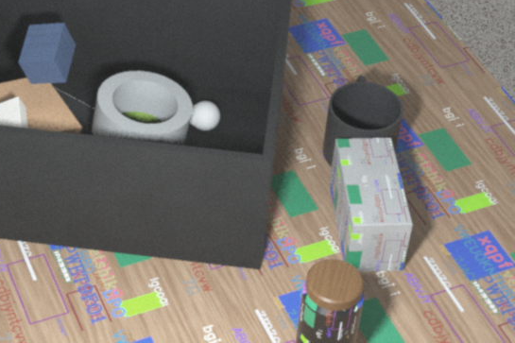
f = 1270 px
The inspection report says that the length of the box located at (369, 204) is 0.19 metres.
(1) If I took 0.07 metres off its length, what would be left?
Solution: 0.12 metres
